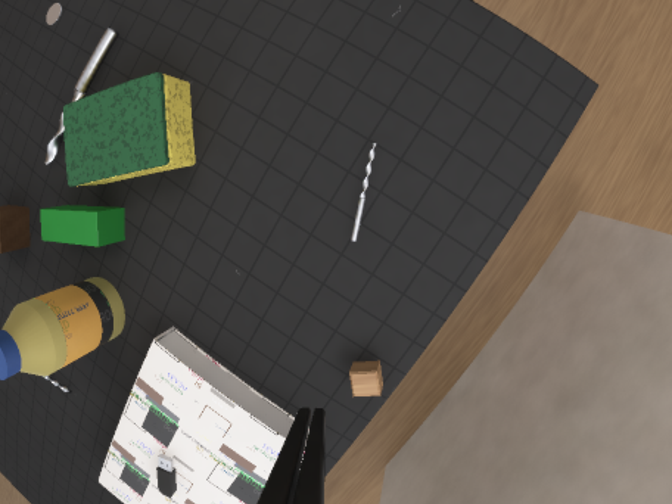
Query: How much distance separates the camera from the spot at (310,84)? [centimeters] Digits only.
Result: 25.5
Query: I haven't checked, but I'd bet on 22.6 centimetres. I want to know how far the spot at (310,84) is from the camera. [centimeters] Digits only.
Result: 25.5
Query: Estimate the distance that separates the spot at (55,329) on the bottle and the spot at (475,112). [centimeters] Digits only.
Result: 30.3
